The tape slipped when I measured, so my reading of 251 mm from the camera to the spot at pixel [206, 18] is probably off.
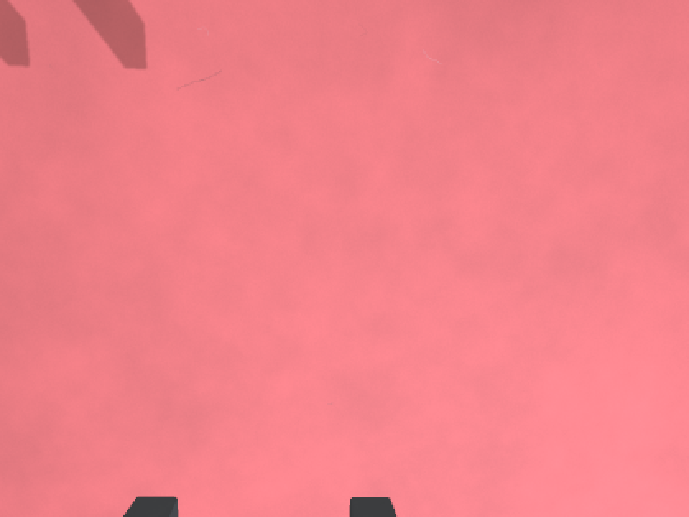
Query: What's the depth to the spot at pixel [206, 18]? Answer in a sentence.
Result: It's roughly 273 mm from the lens.
